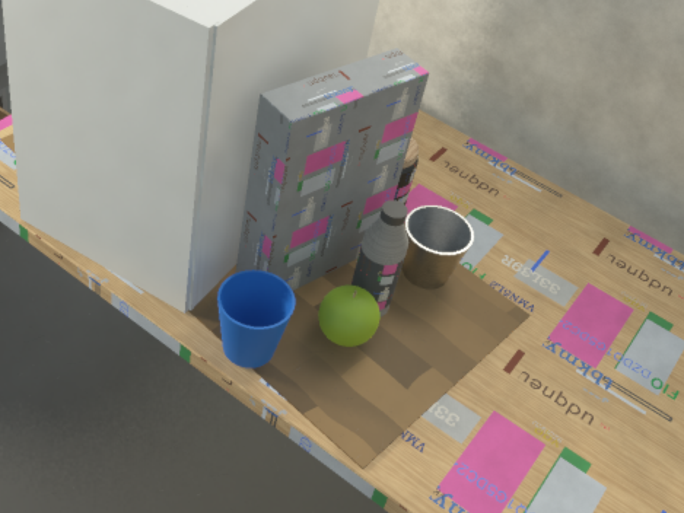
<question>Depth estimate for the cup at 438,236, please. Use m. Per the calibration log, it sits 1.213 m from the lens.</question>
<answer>1.213 m.</answer>
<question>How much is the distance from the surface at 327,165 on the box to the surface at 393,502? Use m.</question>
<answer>0.368 m.</answer>
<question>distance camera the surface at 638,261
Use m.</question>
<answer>1.307 m.</answer>
